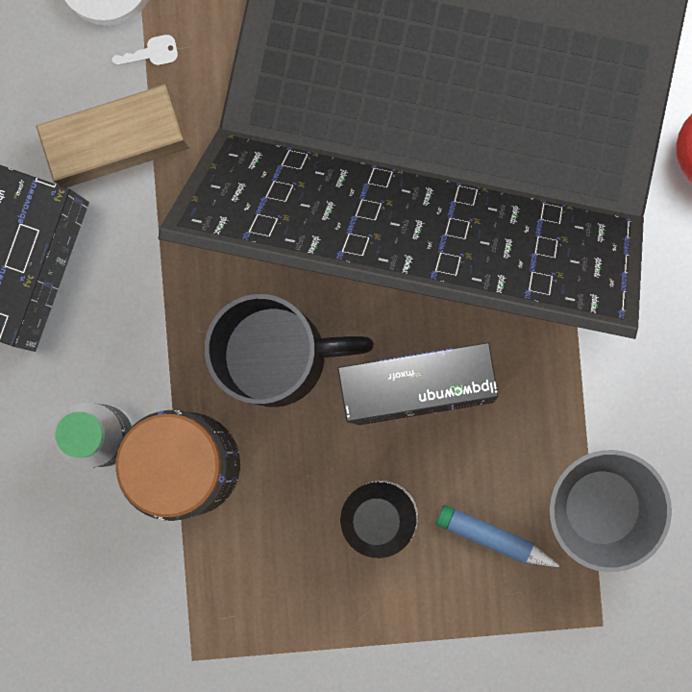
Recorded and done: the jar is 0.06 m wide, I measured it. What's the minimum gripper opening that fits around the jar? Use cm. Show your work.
Real size = 6.0 cm (from the question)
No estimate is needed, so the answer is 6.0 cm.
